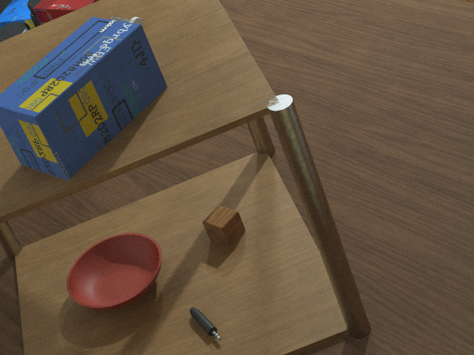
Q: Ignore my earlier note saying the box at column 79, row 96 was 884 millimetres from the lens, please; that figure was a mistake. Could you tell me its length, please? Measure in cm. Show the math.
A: Distance ≈ 85.6 cm
Edges: (15, 153), (147, 41)
Size in pixels = √((147 - 15)² + (153 - 41)²) = 173 px
Focal length ≈ 990 px
Real size = distance · size in pixels / focal length = 85.6 · 173 / 990 = 15.0 cm
